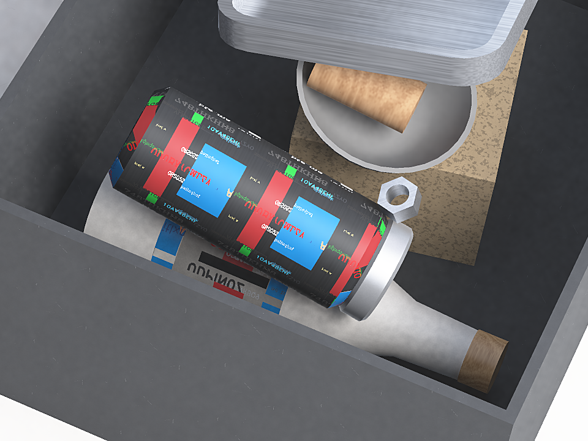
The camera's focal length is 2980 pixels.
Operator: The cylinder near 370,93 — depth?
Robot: 1.56 metres
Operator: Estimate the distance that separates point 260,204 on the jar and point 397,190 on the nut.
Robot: 0.07 metres
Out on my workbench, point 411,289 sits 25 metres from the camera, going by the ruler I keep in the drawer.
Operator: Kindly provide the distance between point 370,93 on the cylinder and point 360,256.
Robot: 0.1 metres
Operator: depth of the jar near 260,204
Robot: 1.51 metres
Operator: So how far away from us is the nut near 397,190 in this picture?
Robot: 1.53 metres
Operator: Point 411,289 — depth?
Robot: Roughly 1.65 metres. The 25 metres figure must have the wrong number or unit.
